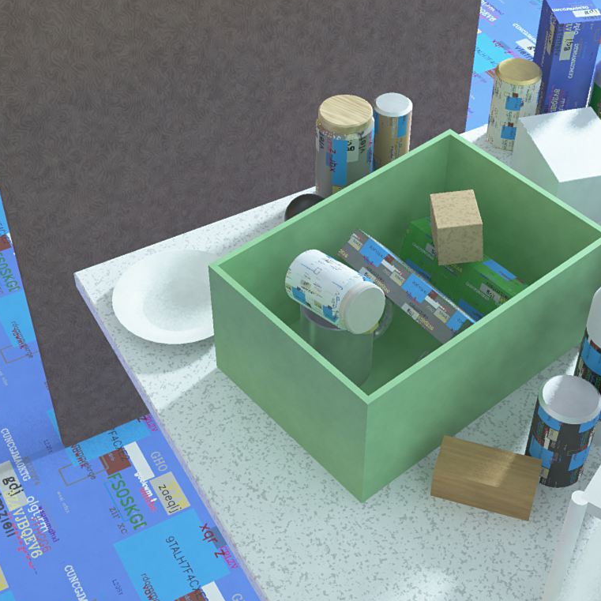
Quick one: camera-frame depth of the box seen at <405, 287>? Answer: 128.8 centimeters
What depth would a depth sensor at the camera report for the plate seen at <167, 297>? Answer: 145.7 centimeters
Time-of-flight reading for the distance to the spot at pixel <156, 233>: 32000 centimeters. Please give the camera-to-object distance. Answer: That 32000 centimeters doesn't fit this picture. I'd estimate 197.3 centimeters.
